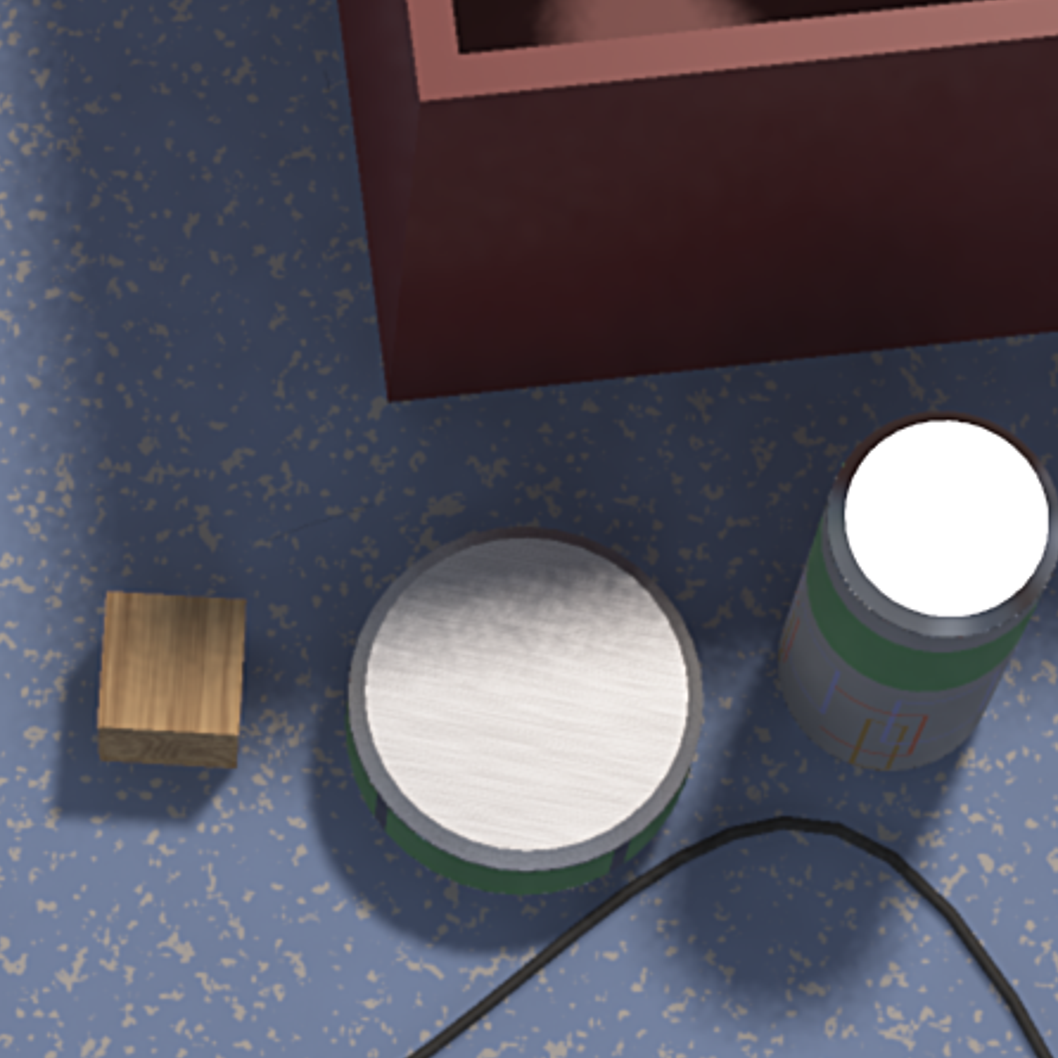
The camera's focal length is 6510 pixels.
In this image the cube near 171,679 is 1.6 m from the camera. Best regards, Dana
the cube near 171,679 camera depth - 1.6 m
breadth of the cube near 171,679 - 0.03 m
